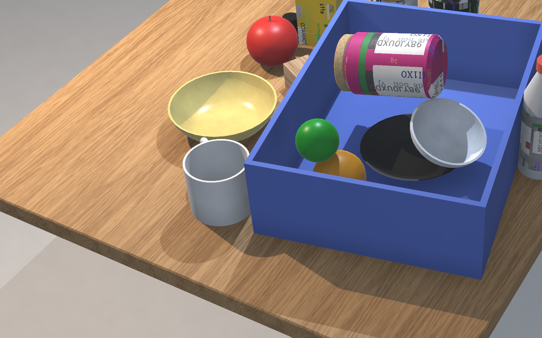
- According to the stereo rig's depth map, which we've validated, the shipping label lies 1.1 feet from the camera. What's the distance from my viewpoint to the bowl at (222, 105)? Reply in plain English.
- The bowl at (222, 105) has a depth from the camera of 5.1 feet.
